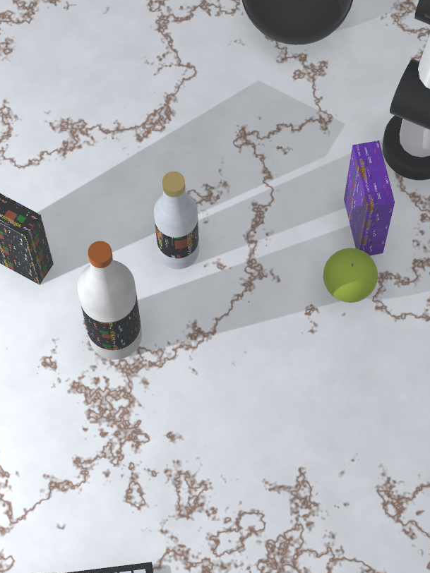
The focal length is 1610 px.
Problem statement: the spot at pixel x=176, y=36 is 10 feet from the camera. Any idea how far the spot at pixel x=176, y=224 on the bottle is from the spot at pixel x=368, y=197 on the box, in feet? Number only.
1
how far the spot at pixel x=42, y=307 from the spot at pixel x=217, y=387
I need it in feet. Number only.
1
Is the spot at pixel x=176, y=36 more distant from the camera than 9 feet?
yes
